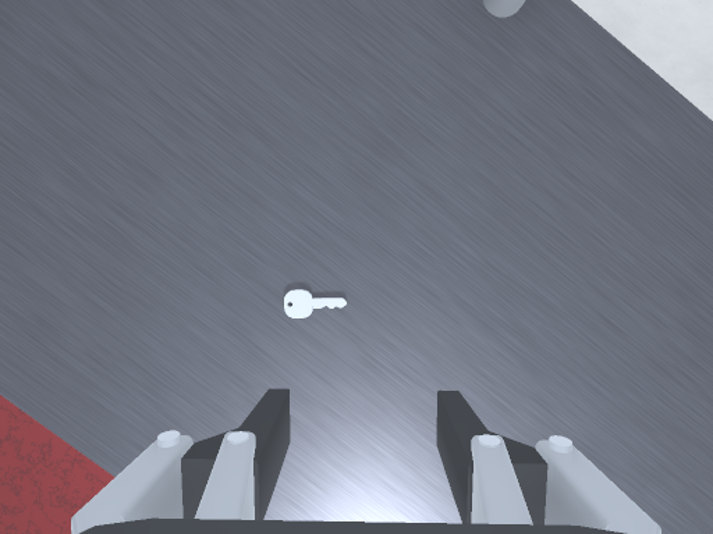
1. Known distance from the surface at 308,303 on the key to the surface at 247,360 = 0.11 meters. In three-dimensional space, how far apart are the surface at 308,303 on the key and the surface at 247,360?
Straight line: 0.11 meters.
